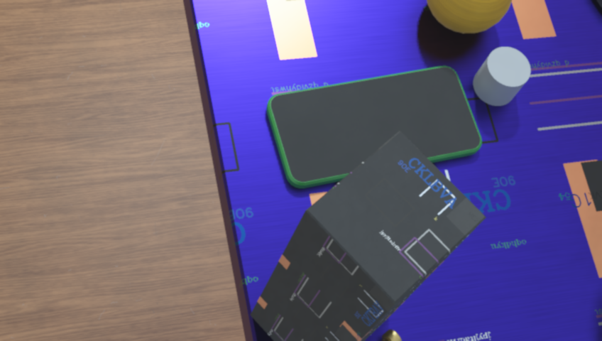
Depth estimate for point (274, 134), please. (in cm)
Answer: 72.6 centimetres
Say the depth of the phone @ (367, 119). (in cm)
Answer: 73.9 centimetres
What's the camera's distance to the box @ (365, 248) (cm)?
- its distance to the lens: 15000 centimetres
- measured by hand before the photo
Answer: That 15000 centimetres doesn't fit this picture. I'd estimate 50.5 centimetres.
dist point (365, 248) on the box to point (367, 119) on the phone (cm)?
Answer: 24.6 centimetres
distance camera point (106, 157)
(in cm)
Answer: 154.2 centimetres
